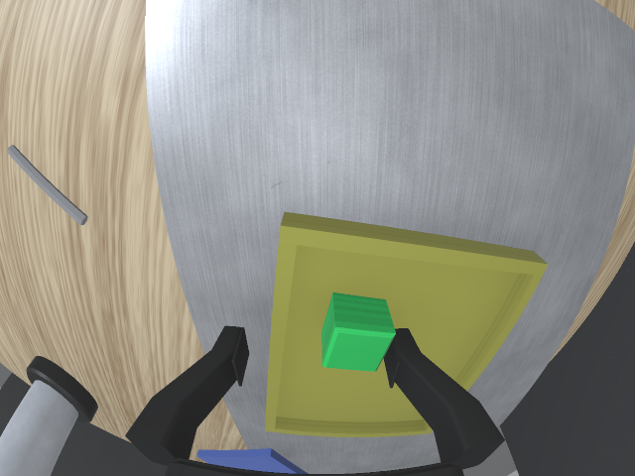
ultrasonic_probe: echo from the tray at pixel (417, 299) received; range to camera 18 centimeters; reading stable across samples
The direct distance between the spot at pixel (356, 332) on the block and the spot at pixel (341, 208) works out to 7 centimeters.
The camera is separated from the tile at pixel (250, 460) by 30 centimeters.
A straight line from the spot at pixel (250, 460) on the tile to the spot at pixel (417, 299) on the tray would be 32 centimeters long.
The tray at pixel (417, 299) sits 18 centimeters from the camera.
